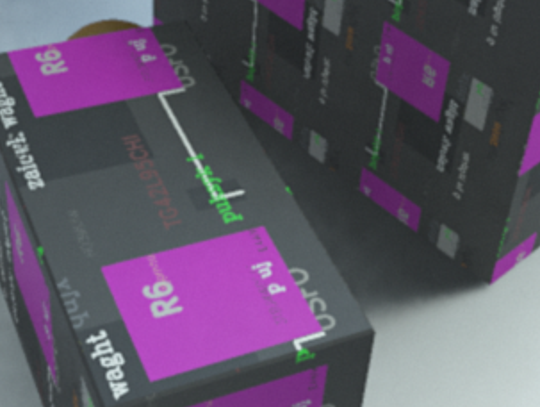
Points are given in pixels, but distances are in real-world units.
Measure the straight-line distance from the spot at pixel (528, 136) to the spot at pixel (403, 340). ~7.1 cm
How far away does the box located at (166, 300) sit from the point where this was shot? ~27.7 cm
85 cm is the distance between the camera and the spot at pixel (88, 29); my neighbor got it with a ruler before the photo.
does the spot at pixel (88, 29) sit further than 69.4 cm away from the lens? yes
